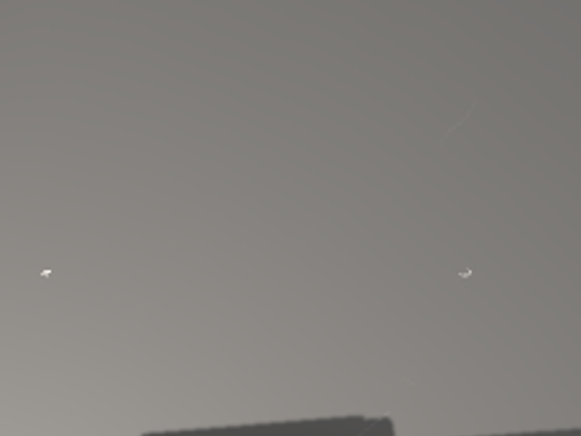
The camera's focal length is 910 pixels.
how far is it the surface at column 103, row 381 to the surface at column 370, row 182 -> ~88 mm
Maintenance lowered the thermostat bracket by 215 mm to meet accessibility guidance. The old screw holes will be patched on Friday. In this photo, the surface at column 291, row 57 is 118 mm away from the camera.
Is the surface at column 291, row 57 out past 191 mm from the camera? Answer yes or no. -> No
